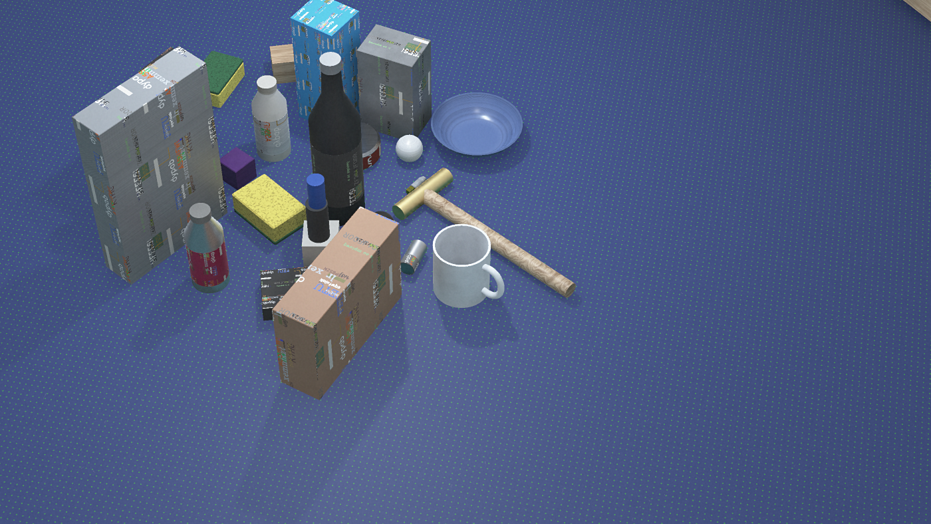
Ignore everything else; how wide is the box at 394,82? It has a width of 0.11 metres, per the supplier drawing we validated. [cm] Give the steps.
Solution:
Physical span ≈ 11.0 cm (your figure)
No estimate is needed, so the answer is 11.0 cm.
